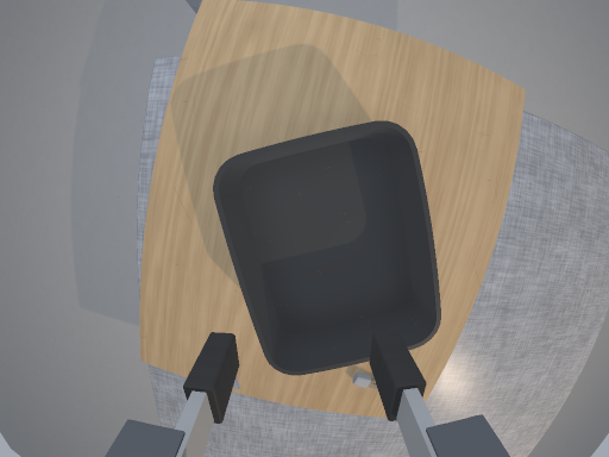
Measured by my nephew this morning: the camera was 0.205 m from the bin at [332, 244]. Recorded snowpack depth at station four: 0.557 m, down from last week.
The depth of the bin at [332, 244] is 0.205 m.
